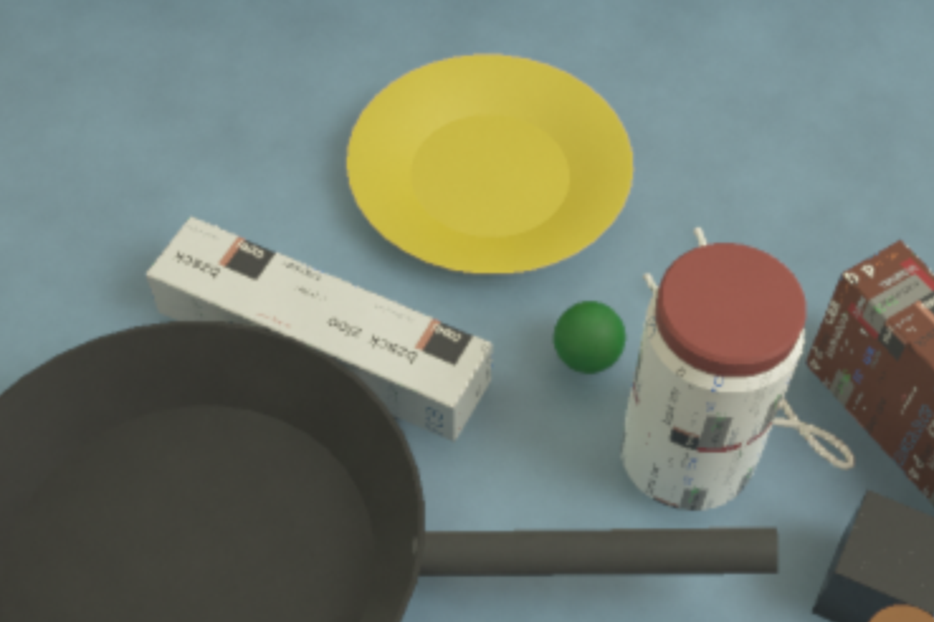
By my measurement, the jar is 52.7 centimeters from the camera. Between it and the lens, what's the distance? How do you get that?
Distance = 52.7 cm (from the question)
There's nothing to calculate: the depth is 52.7 cm.
